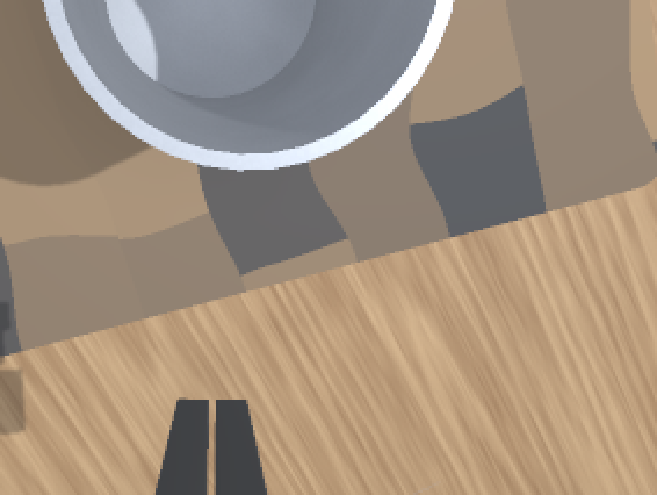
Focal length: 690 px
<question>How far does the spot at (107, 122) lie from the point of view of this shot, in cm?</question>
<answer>21.7</answer>
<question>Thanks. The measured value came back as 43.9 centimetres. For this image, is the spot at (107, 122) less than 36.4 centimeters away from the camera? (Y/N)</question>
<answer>N</answer>
